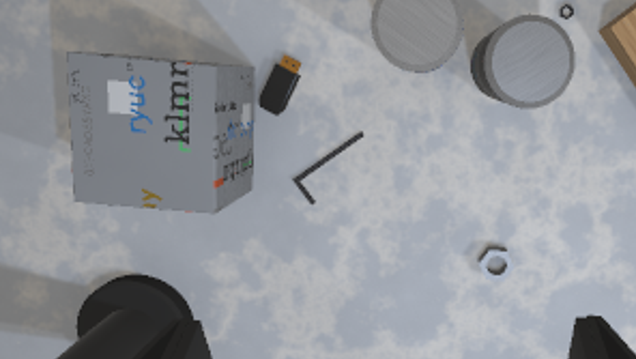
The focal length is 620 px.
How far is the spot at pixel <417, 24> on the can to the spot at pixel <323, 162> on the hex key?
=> 180 millimeters
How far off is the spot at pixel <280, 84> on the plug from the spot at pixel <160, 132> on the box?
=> 105 millimeters
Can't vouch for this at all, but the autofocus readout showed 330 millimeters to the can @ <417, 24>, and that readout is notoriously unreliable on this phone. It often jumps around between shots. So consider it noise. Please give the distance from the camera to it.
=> 351 millimeters
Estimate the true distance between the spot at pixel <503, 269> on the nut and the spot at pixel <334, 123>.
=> 183 millimeters
